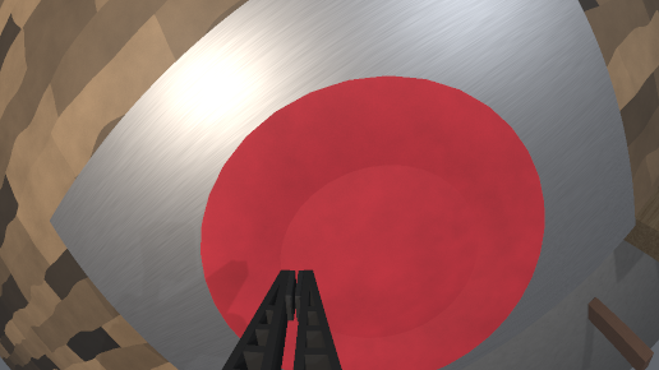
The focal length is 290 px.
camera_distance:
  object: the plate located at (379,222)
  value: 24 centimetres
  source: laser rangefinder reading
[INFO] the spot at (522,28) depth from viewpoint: 19.6 centimetres
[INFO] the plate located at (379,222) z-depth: 24 centimetres
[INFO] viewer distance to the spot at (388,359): 27.8 centimetres
